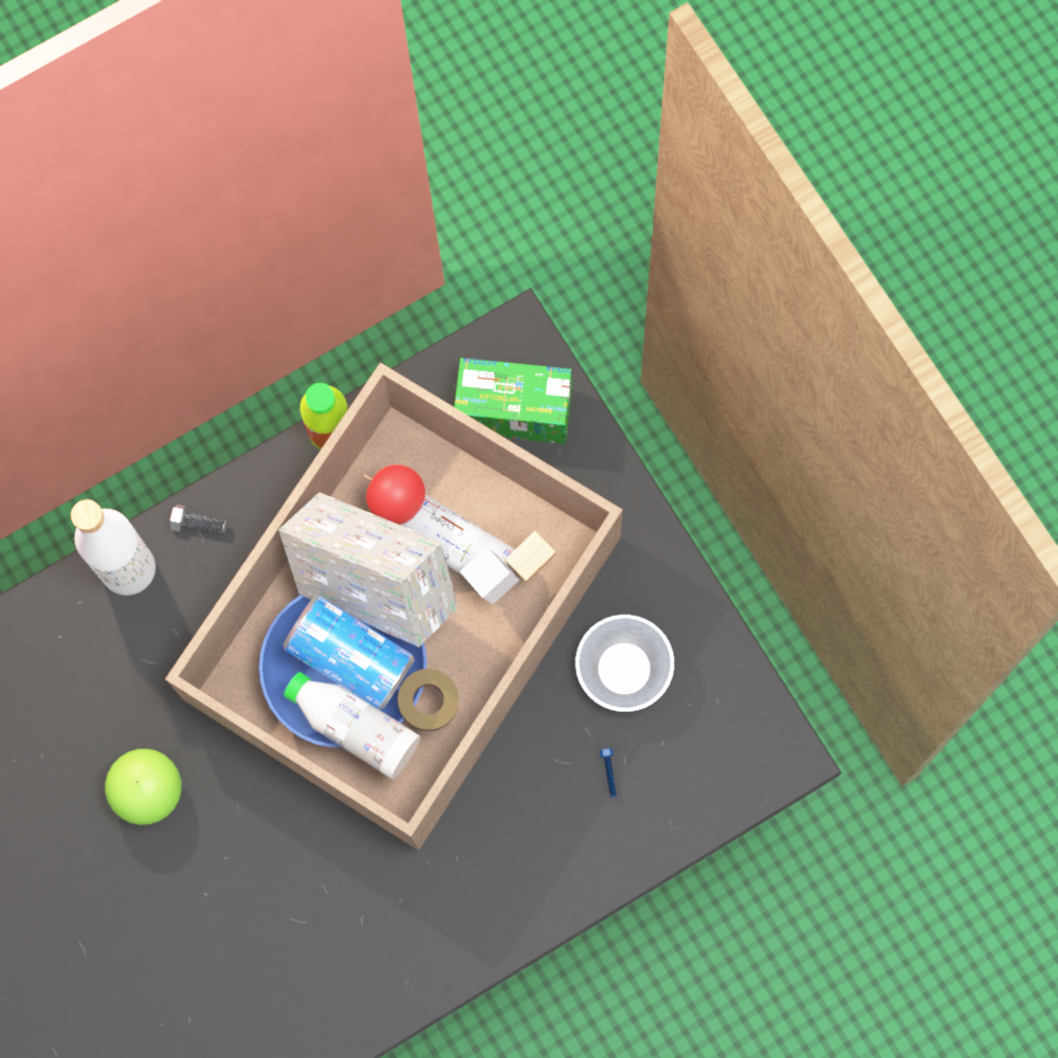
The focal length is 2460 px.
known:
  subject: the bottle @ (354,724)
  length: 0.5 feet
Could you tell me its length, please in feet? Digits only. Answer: 0.5
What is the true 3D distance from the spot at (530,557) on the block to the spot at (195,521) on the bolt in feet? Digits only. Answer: 1.3
